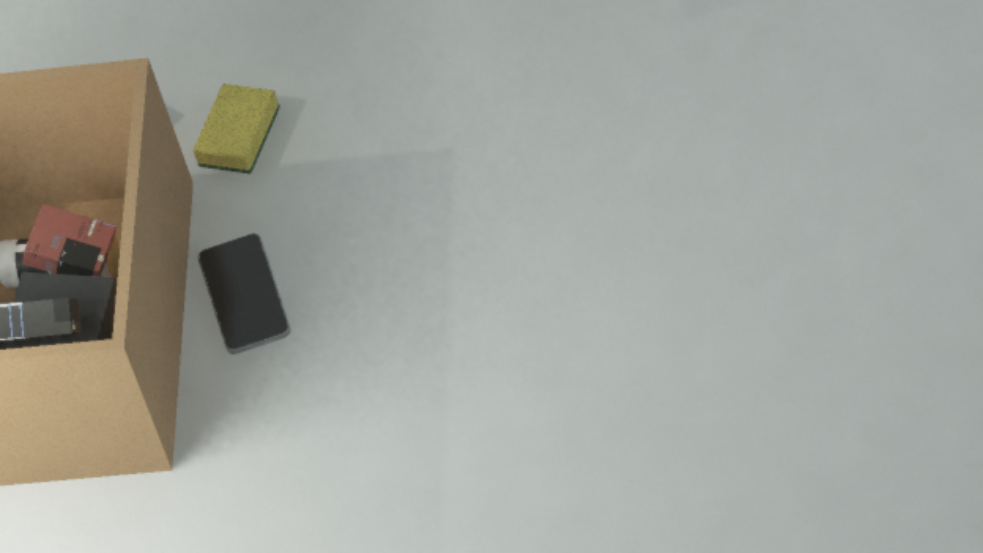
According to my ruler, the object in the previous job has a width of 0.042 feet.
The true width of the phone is 0.2 feet.
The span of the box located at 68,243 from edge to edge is 0.3 feet.
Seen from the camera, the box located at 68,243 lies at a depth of 16.7 feet.
